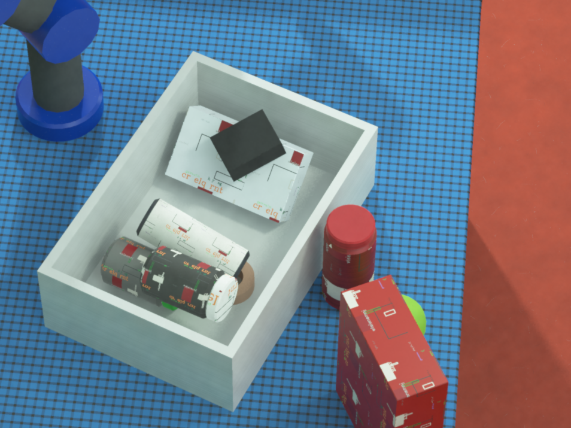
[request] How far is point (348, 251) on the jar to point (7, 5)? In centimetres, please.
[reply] 49 centimeters
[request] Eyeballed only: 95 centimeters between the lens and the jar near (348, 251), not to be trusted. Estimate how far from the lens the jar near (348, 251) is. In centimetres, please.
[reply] 271 centimeters
